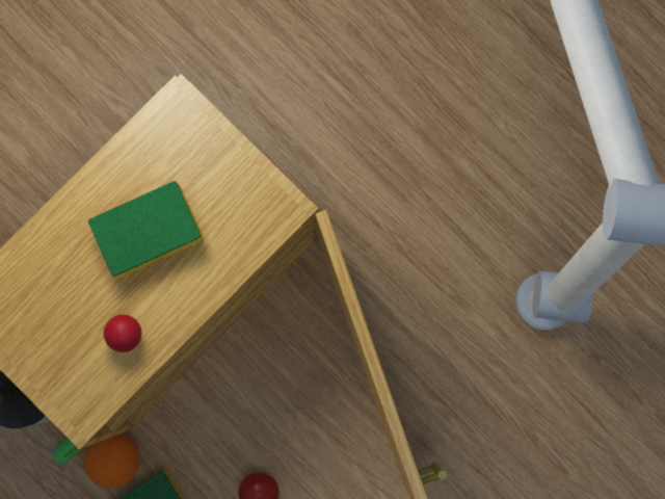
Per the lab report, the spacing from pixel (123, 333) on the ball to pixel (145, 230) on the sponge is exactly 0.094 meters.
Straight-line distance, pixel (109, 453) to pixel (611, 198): 0.633 meters.
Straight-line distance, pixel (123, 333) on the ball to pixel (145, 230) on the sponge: 0.094 meters.
